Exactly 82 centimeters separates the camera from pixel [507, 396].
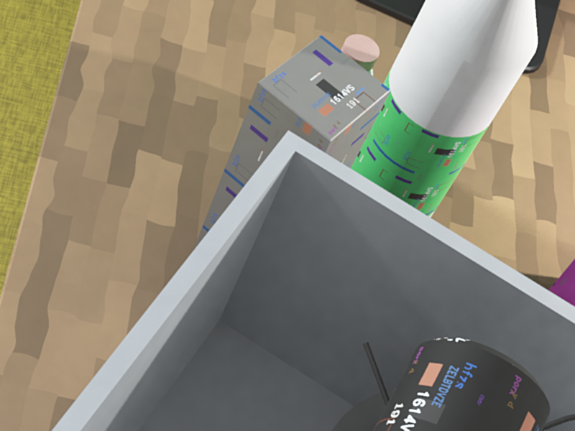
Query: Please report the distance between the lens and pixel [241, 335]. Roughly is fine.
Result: 113 centimeters
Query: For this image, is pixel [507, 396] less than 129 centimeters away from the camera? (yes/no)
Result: yes
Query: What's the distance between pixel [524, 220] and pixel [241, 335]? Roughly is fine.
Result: 36 centimeters
